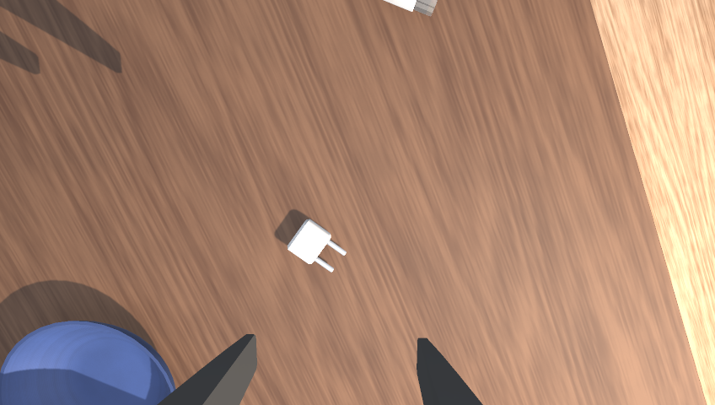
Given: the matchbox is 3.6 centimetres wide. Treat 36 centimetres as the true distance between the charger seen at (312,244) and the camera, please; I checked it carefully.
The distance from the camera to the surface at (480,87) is 35 centimetres.
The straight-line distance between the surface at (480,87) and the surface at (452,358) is 33 centimetres.
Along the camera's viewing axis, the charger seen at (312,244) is 36 centimetres out.
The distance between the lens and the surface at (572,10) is 34 centimetres.
